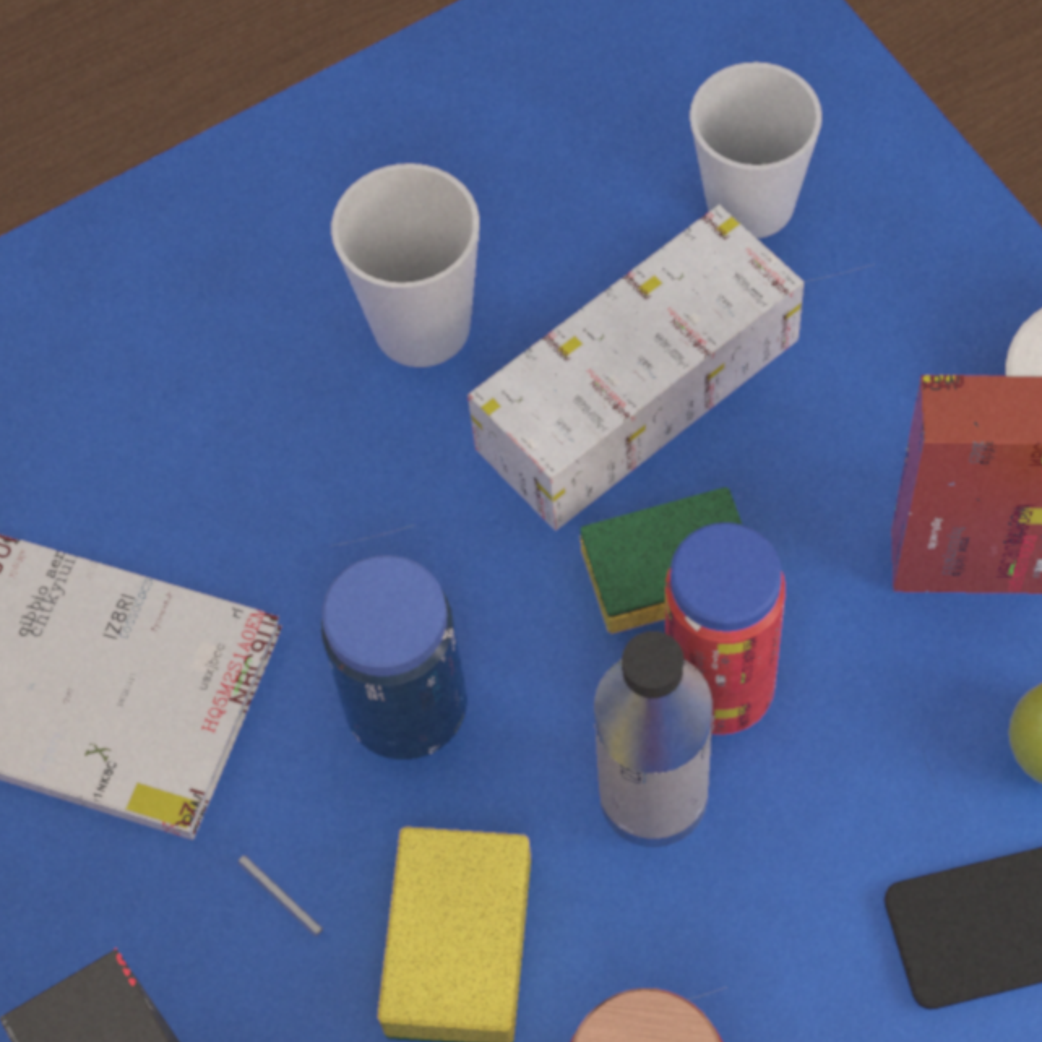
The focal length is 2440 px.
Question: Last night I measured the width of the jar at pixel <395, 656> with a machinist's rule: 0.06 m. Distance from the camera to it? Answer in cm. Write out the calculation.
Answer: Physical span = 6.0 cm (from the question)
Edges: (332, 676), (457, 638)
Span in the image = √((457 − 332)² + (676 − 638)²) = 131 px
Depth = focal length × physical span ÷ span in the image = 2440 × 6.0 ÷ 131 = 111.8 cm
